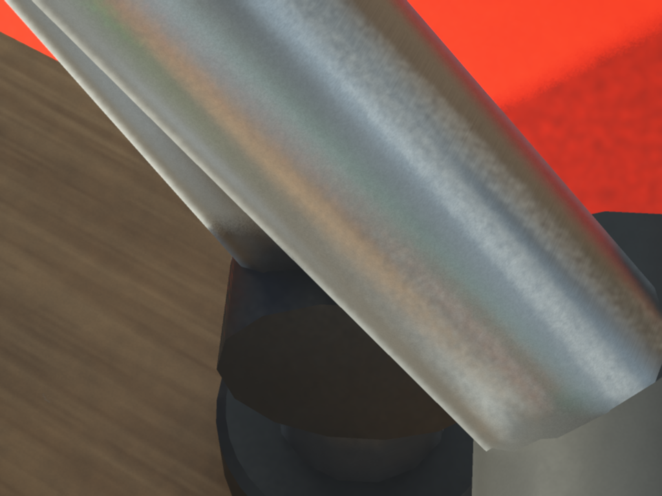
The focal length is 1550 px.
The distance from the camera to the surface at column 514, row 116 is 164.2 centimeters.
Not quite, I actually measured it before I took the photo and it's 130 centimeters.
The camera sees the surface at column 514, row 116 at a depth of 130 centimeters.
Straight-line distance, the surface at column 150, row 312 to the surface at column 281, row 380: 14.5 centimeters.
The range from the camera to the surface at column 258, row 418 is 46.5 centimeters.
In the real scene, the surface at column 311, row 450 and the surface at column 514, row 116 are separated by 88.4 centimeters, point to point.
